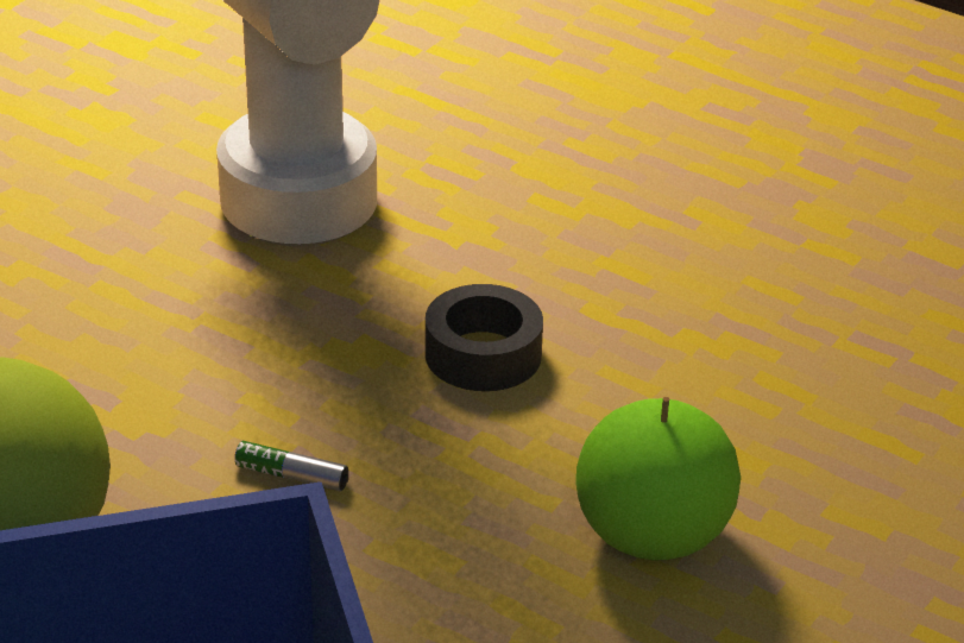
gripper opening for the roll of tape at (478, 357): 4.8 cm
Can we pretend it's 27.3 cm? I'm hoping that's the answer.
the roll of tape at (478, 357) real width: 4.8 cm
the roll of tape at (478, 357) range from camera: 90.1 cm
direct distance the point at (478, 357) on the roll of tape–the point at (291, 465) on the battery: 9.4 cm
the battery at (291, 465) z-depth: 85.9 cm
